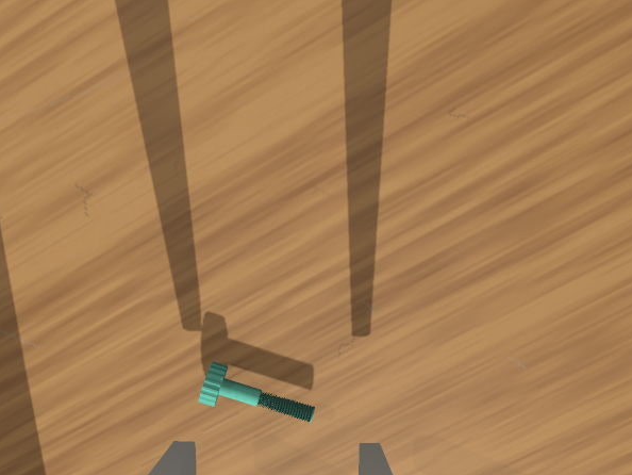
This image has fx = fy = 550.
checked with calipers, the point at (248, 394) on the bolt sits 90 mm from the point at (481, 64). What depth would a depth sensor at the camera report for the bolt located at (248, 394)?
129 mm

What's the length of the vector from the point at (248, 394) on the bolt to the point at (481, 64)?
90 mm

